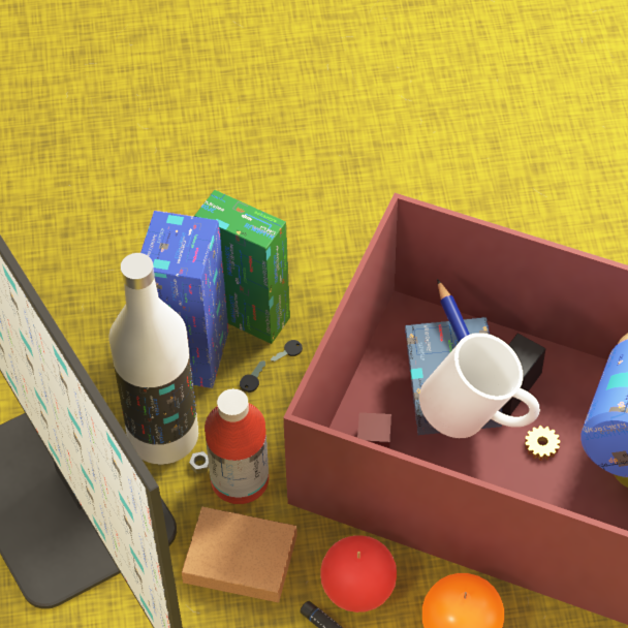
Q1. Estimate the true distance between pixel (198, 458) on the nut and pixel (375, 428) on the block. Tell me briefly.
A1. 0.19 meters

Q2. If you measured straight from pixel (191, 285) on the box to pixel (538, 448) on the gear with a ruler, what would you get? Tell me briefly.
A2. Around 0.41 meters.

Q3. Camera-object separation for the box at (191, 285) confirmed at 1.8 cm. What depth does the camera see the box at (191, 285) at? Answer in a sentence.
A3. I think there's been a mix-up: it looks like 1.82 meters, not 1.8 cm.

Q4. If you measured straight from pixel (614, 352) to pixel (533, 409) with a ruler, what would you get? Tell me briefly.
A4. About 0.13 meters.

